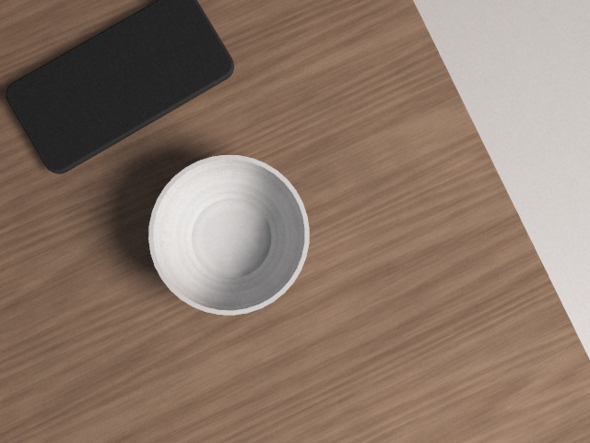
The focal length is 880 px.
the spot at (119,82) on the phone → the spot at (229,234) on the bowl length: 5.1 in
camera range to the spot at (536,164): 62.3 in
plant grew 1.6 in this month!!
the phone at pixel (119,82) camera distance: 23.9 in
